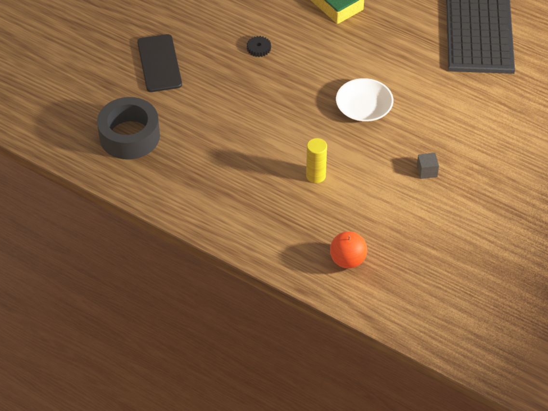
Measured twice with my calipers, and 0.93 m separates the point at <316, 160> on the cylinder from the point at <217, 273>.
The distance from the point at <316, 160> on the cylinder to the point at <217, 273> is 0.93 m.
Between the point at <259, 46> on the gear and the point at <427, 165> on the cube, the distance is 0.51 m.
